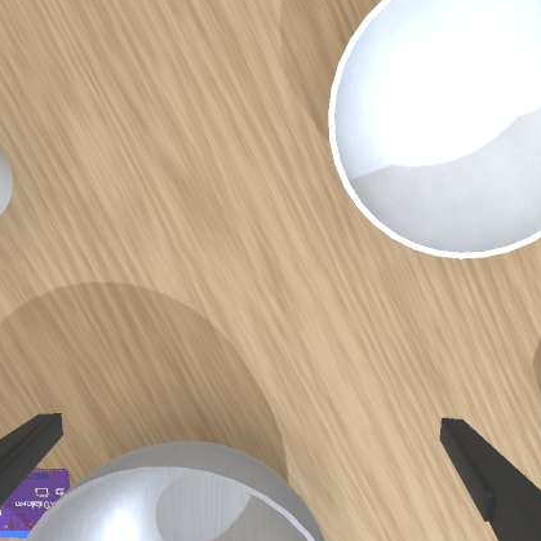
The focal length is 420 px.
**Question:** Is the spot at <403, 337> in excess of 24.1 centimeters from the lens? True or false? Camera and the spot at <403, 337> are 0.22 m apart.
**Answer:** false

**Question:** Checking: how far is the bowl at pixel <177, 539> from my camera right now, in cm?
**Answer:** 25.6

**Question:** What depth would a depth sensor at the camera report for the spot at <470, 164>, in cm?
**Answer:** 19.5

